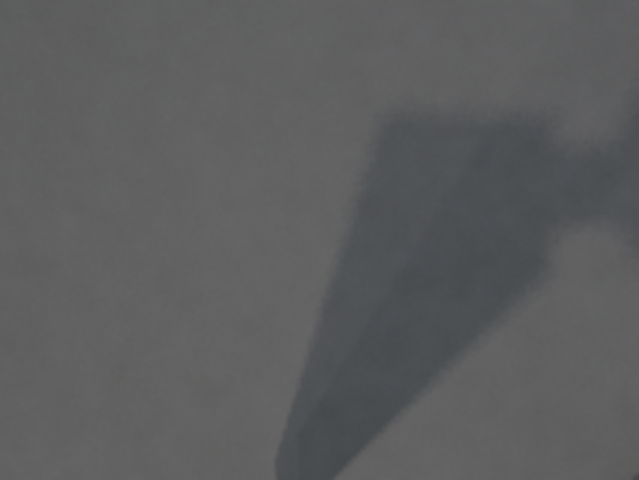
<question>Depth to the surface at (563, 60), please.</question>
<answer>Roughly 14.6 cm from the viewpoint.</answer>
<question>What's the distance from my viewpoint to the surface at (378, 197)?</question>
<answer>It's roughly 16 cm from the lens.</answer>
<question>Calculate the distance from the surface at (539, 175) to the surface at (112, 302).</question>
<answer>Looks like 9.1 cm.</answer>
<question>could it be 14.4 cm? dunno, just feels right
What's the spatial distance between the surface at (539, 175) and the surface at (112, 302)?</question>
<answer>Around 9.1 cm.</answer>
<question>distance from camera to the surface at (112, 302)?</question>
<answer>Approximately 17.8 cm.</answer>
